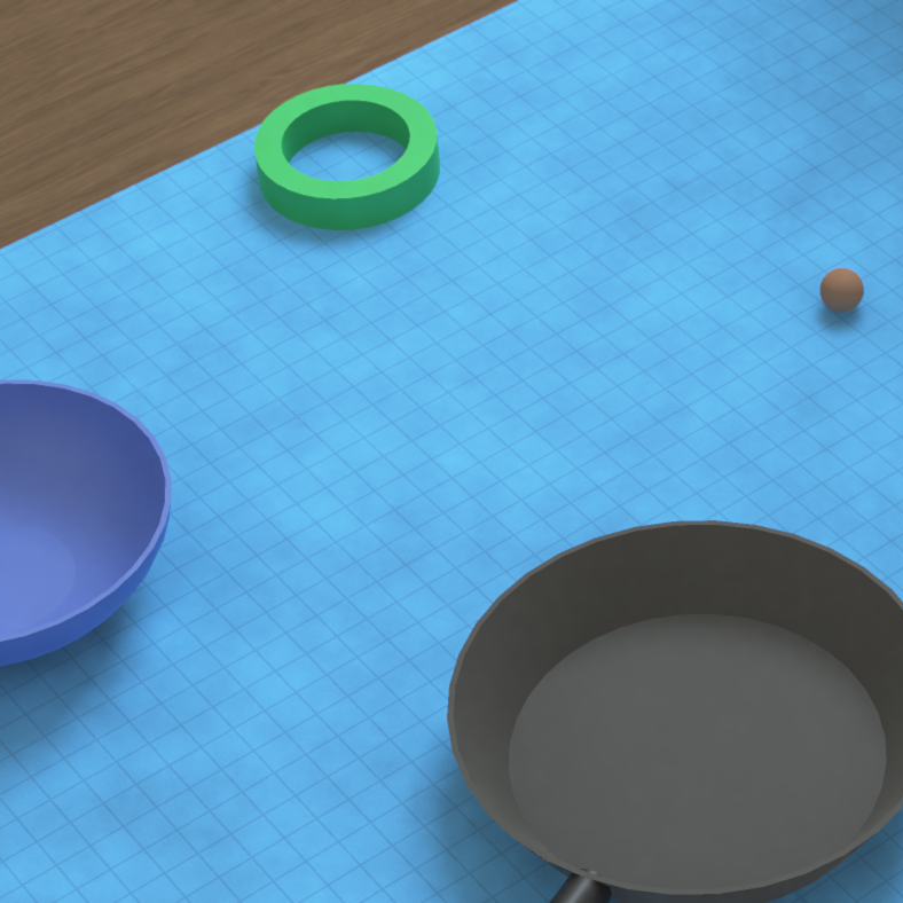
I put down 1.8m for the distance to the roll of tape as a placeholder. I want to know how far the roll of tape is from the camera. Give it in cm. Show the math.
True size ≈ 10.6 cm
Opposite edges: (258, 169), (438, 144)
Size in pixels = √((438 - 258)² + (169 - 144)²) = 182 px
Focal length ≈ 3230 px
Depth = focal length · true size / size in pixels = 3230 · 10.6 / 182 = 188.1 cm
